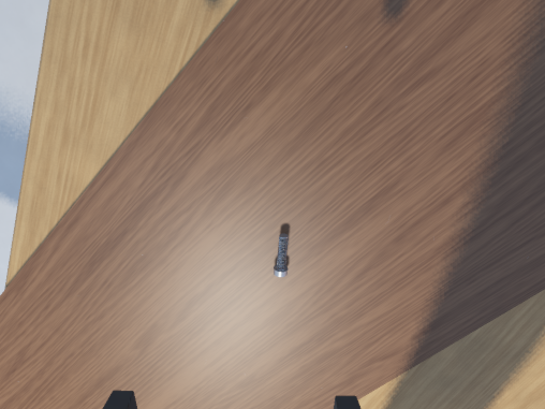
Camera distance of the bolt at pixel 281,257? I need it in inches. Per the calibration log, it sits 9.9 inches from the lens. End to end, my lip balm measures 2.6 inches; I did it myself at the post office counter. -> 9.9 inches.
